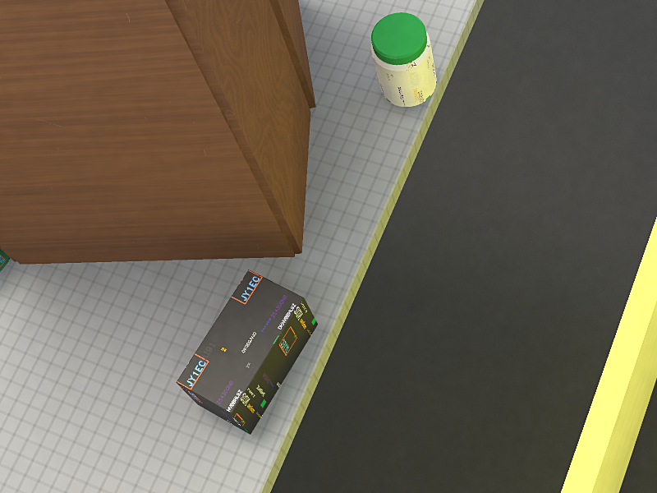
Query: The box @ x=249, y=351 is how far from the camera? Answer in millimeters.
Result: 1048 millimeters
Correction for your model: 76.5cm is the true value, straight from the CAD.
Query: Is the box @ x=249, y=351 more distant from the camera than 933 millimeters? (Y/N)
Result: N
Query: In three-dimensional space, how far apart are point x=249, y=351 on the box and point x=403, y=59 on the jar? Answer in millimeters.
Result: 239 millimeters
